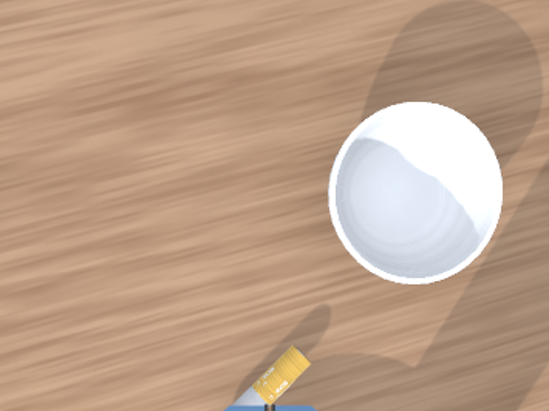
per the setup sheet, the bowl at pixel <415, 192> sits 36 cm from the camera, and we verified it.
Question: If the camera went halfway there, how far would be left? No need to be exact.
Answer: 18 cm

